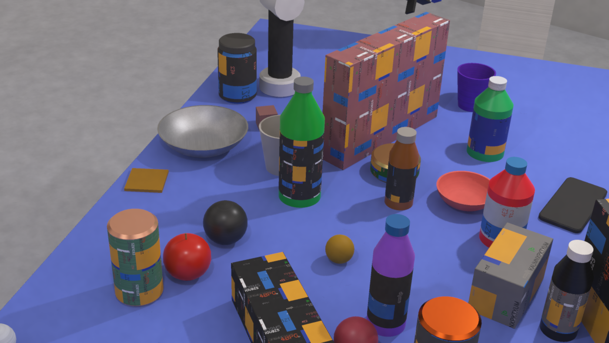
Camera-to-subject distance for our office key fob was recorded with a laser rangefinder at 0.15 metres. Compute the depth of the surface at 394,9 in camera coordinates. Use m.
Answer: 4.179 metres
